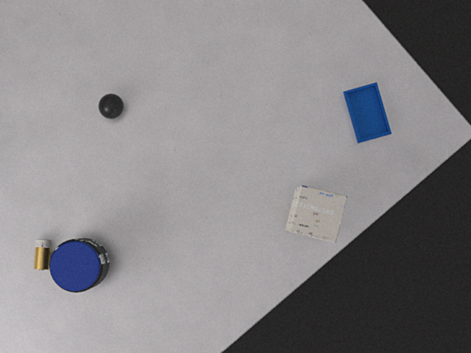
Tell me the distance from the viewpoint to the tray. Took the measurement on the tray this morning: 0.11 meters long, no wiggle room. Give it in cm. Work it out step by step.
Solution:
Physical size = 11.0 cm (given)
Opposite edges: (359, 86), (374, 138)
Size in pixels = sqrt((374 - 359)^2 + (138 - 86)^2) = 54 px
Focal length: about 1270 px
Distance from the camera = focal length * physical size / size in pixels = 1270 * 11.0 / 54 = 258.7 cm
